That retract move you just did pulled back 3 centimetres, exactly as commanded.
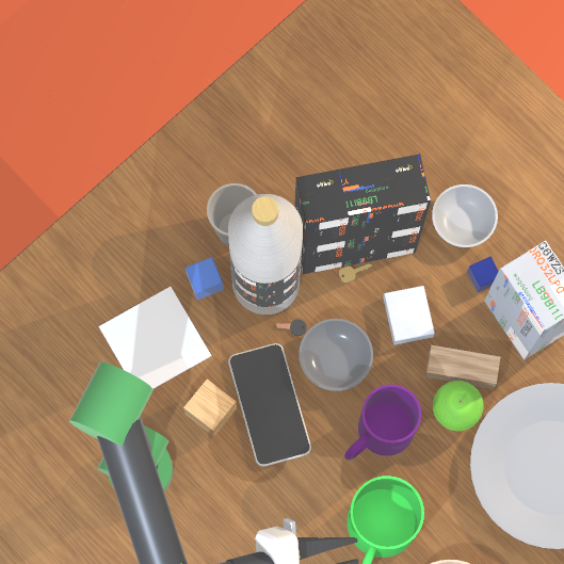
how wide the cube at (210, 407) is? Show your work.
Depth ≈ 212.4 cm
Opposite edges: (194, 394), (226, 420)
Span in the image = √((226 − 194)² + (420 − 394)²) = 41 px
Focal length ≈ 1690 px
Actual span = depth × span in the image / focal length = 212.4 × 41 / 1690 = 5.2 cm
